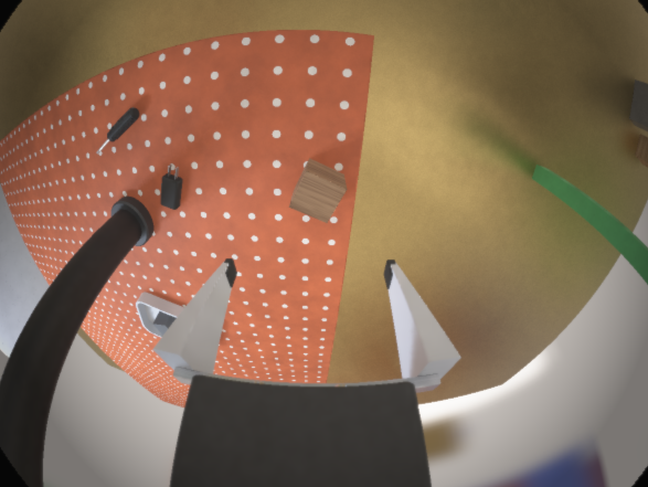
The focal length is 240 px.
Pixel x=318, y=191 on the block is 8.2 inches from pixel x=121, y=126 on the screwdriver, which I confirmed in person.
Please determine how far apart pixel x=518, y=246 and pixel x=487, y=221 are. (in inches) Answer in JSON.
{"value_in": 13.6}
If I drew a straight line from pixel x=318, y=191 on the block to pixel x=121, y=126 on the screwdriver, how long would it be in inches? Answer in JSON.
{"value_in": 8.2}
